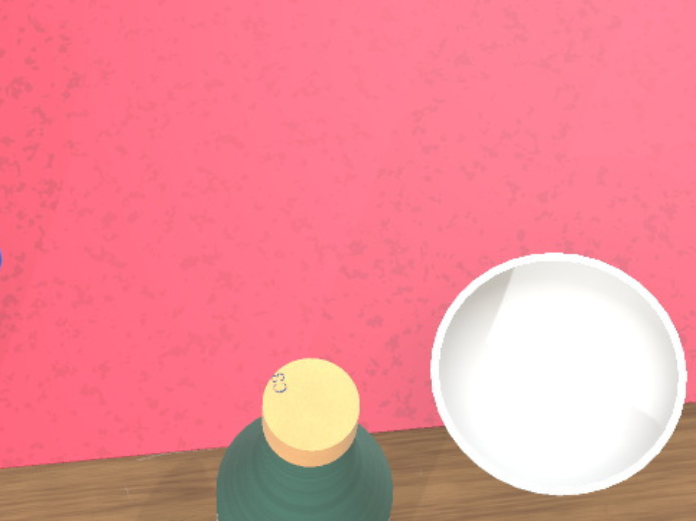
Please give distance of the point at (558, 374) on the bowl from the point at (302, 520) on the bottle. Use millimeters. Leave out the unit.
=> 220
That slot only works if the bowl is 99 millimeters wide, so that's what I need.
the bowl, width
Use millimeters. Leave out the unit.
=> 97
